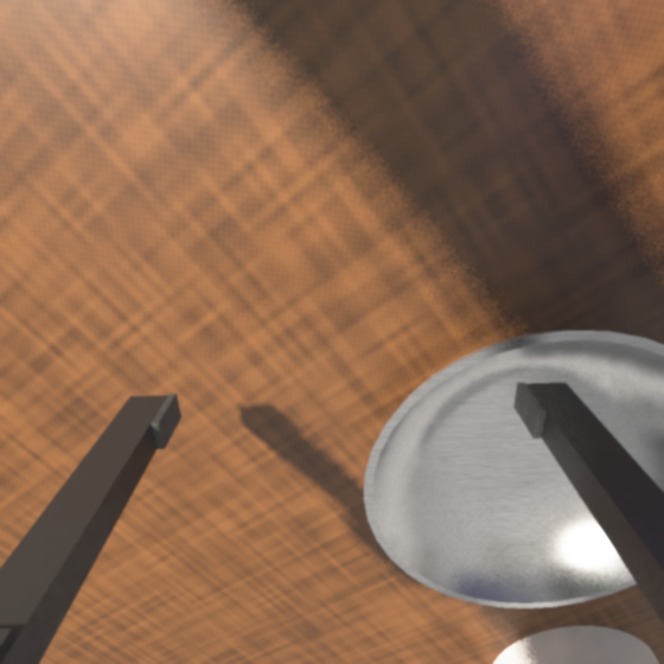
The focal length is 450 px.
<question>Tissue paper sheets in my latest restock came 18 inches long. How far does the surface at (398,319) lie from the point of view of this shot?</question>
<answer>6.4 inches</answer>
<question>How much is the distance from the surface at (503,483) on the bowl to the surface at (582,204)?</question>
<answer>4.5 inches</answer>
